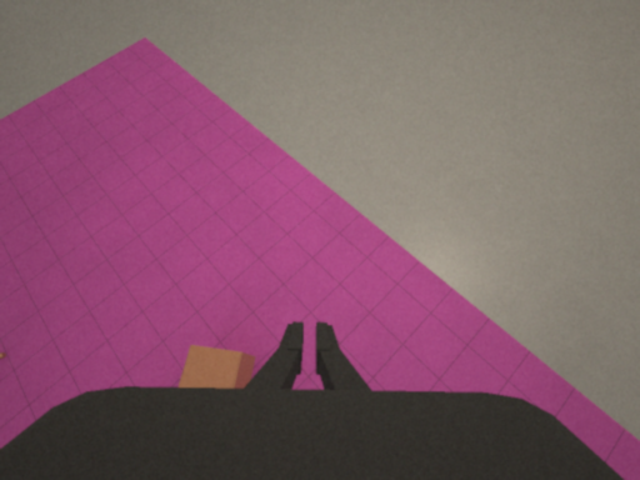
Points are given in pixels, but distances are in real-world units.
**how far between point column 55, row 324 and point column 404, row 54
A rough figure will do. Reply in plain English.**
171 centimeters or so.

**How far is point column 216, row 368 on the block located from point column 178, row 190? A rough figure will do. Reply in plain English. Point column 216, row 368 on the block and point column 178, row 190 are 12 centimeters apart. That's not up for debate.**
It comes to 12 centimeters.

